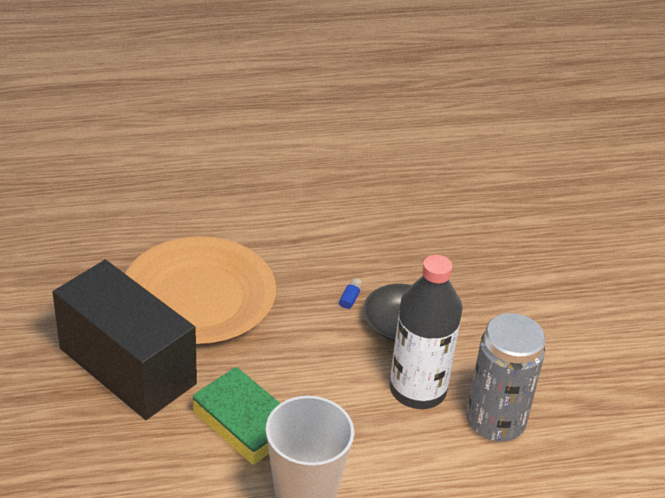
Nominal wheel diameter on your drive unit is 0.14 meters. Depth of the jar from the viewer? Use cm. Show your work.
Real size ≈ 6.6 cm
Edge pixels: (474, 369), (536, 384)
Size in pixels = √((536 − 474)² + (384 − 369)²) = 64 px
Focal length ≈ 1160 px
Depth = focal length × real size ÷ size in pixels = 1160 × 6.6 ÷ 64 = 119.6 cm
